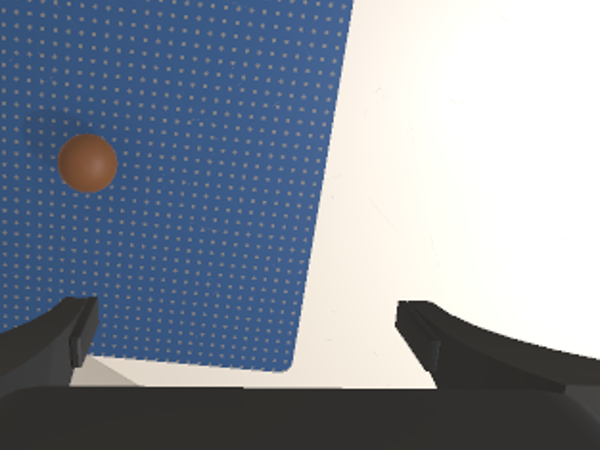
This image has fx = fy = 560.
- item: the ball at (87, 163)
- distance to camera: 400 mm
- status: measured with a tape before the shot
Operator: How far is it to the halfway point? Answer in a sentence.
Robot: It works out to 200 mm.
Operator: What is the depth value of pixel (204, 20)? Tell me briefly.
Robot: Depth: 429 mm.
